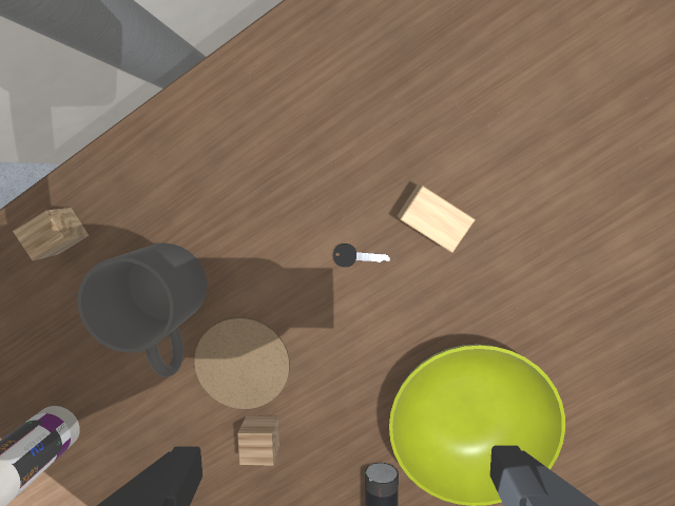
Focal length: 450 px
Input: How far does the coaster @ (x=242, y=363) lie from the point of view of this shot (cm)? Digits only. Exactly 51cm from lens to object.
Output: 51
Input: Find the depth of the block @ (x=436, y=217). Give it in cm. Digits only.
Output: 43.4
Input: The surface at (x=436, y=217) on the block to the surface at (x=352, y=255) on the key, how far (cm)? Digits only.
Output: 10
